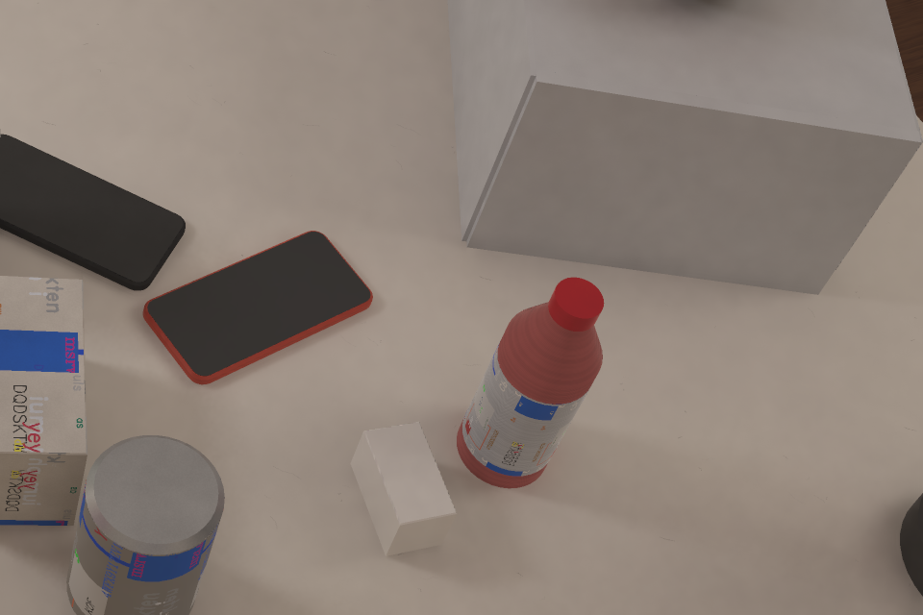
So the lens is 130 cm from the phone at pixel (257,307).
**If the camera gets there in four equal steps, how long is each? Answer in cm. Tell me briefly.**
Going by the figure you gave, it's 32.5 cm.

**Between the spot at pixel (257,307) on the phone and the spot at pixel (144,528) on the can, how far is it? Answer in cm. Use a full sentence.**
The straight-line distance between the spot at pixel (144,528) on the can and the spot at pixel (257,307) on the phone is 28.8 cm.

